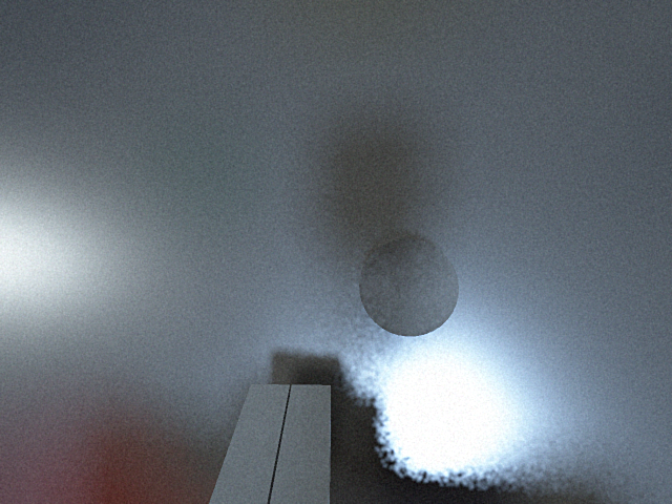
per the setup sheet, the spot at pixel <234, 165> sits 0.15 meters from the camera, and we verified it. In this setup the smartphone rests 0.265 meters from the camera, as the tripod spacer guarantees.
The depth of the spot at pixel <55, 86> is 0.174 meters.
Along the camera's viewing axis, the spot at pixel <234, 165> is 0.15 meters out.
